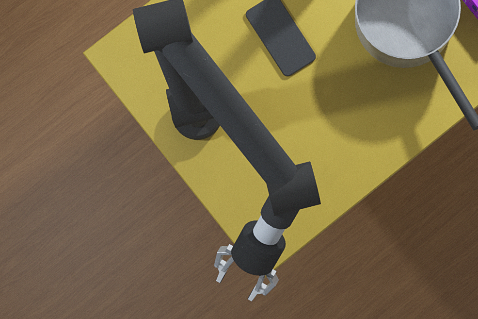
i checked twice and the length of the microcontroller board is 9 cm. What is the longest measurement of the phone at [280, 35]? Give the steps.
Depth ≈ 302.9 cm
Endpoints: (259, 3), (301, 68)
Size in pixels = sqrt((301 - 259)^2 + (68 - 3)^2) = 77 px
Focal length ≈ 1550 px
Actual size = depth * size in pixels / focal length = 302.9 * 77 / 1550 = 15.0 cm
